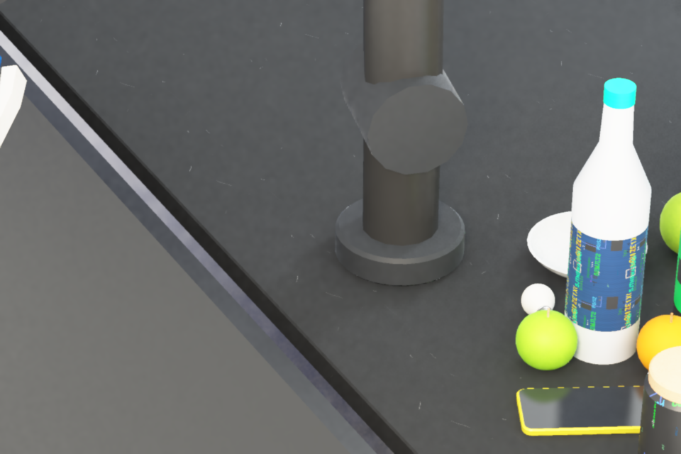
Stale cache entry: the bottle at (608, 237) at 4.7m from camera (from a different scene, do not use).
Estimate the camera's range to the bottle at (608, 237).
2.42m
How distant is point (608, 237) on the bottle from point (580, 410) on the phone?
0.17m
